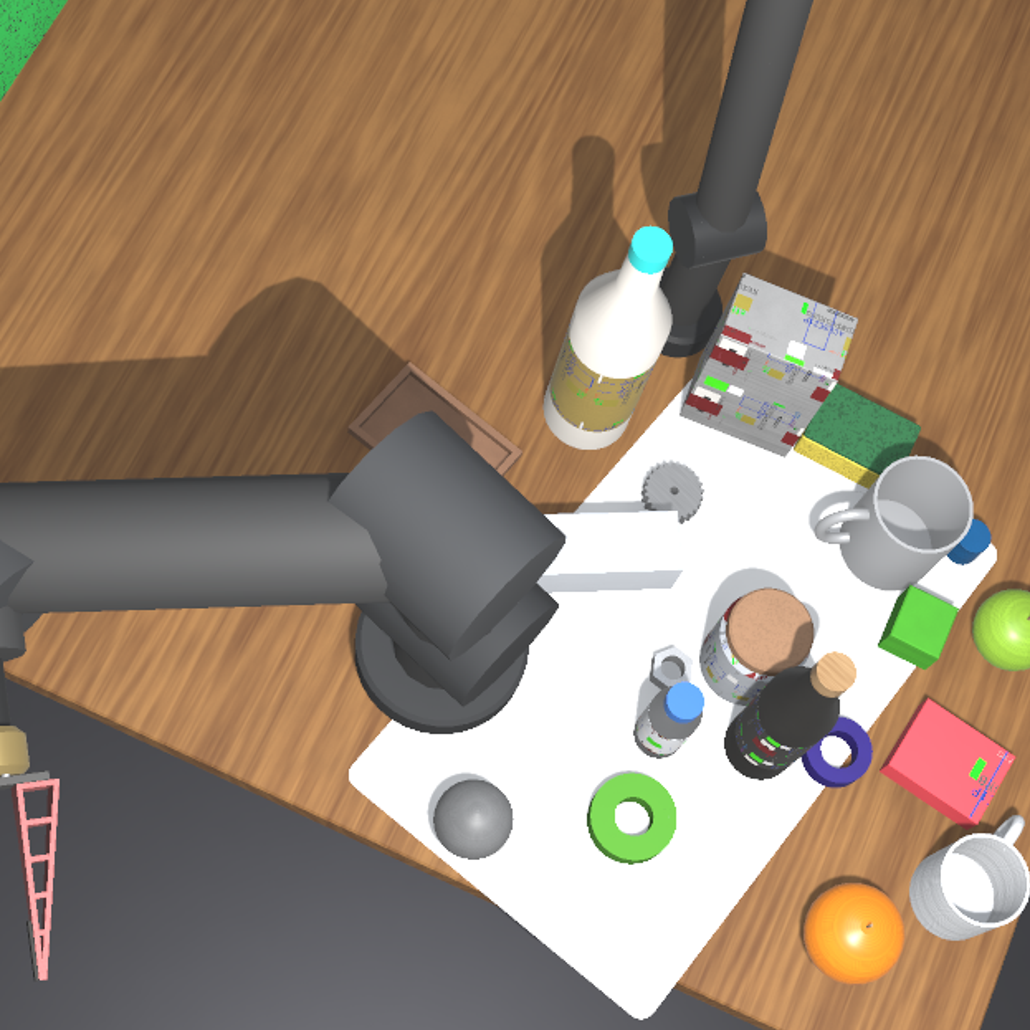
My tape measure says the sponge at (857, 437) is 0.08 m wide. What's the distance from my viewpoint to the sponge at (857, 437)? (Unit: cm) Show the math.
Actual size ≈ 8.0 cm (as stated)
Edge pixels: (813, 416), (897, 459)
Size in pixels = √((897 - 813)² + (459 - 416)²) = 94 px
Focal length ≈ 1890 px
Distance from the camera = focal length × actual size / size in pixels = 1890 × 8.0 / 94 = 160.9 cm
